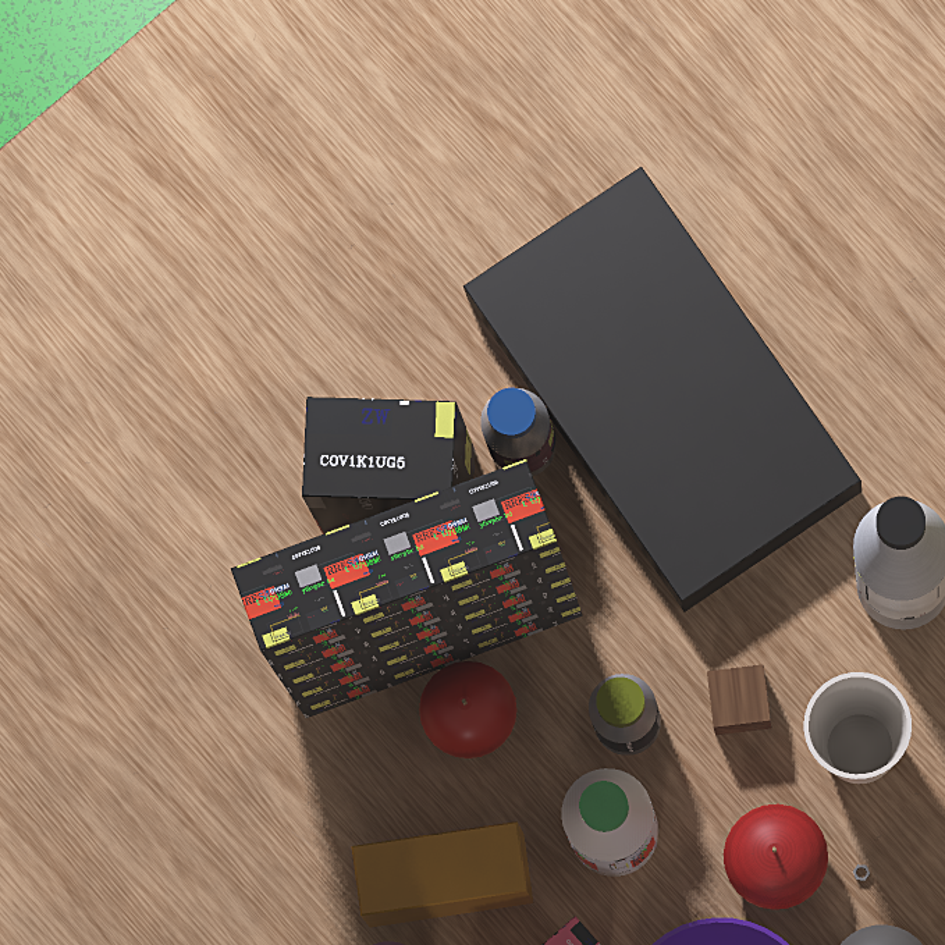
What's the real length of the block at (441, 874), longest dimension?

0.11 metres

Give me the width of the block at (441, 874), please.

0.05 metres

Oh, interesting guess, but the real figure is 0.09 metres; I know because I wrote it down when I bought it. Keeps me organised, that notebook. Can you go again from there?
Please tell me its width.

0.09 metres

